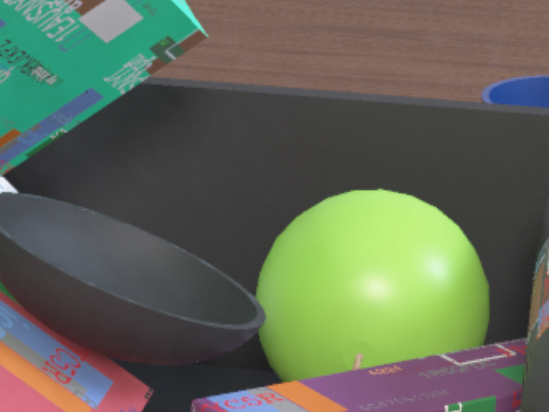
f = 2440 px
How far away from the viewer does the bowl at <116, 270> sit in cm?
83.9
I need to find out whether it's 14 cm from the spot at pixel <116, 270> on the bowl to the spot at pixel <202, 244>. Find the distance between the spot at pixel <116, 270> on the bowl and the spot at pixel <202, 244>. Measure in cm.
14.1
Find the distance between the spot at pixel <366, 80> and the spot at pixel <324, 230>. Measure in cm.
58
